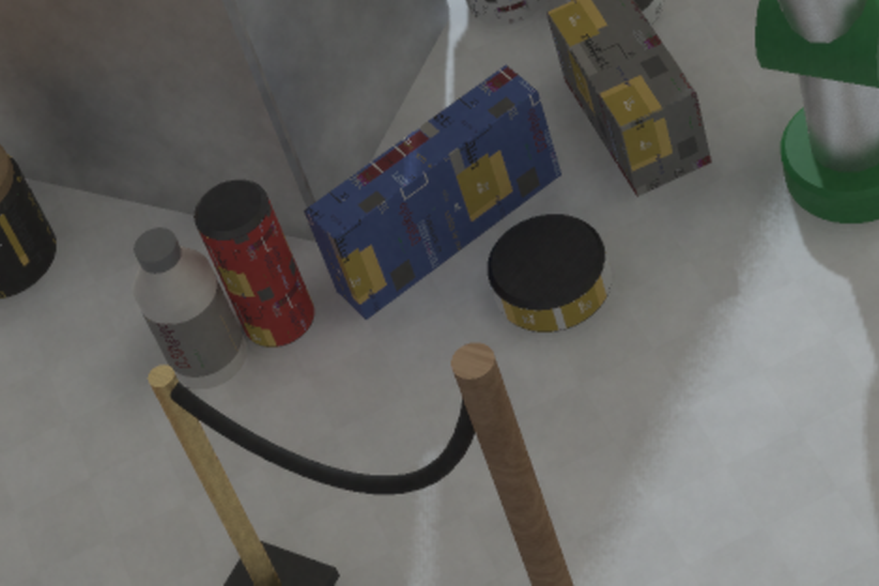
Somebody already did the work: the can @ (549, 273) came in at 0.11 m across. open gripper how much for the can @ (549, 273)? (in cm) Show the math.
Actual span = 11.0 cm, as given
Answer: 11.0 cm
